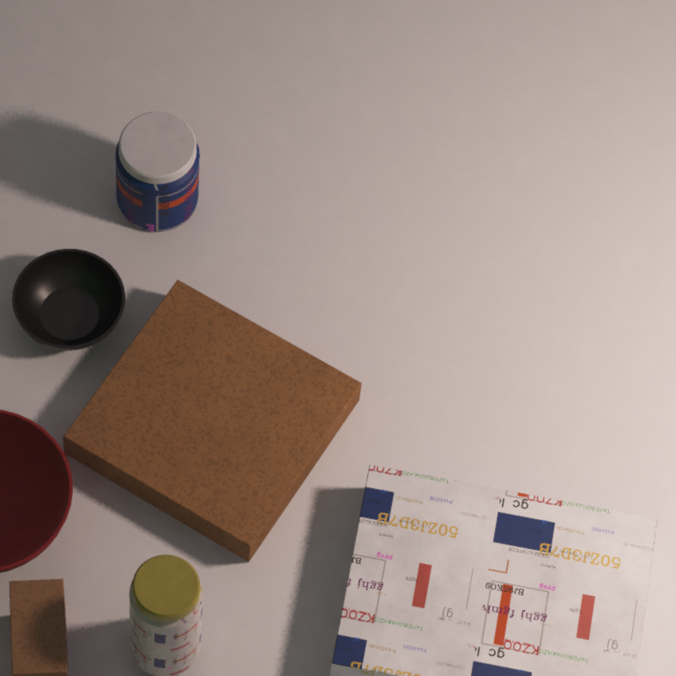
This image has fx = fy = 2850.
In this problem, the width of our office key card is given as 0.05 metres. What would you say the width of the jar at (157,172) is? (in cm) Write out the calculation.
Distance ~ 282.0 cm
Opposite edges: (116, 171), (198, 171)
Size in pixels = 198 - 116 = 82 px
Real size = distance * size in pixels / focal length = 282.0 * 82 / 2850 = 8.1 cm
